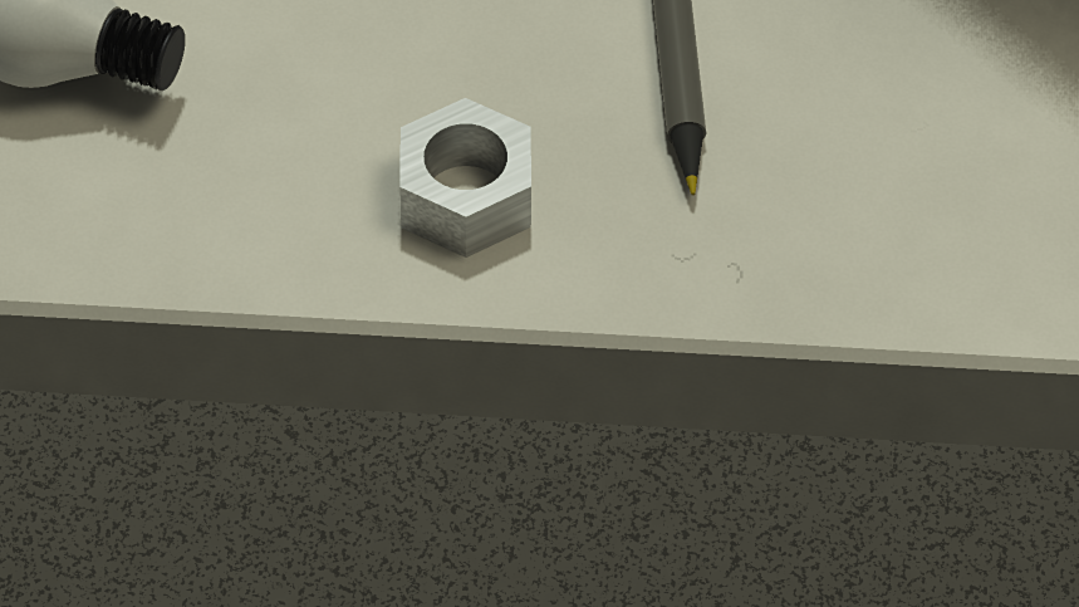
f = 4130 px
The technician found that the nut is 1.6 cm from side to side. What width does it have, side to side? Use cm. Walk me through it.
Actual size ≈ 1.6 cm (your figure)
There's nothing to calculate: the width is 1.6 cm.
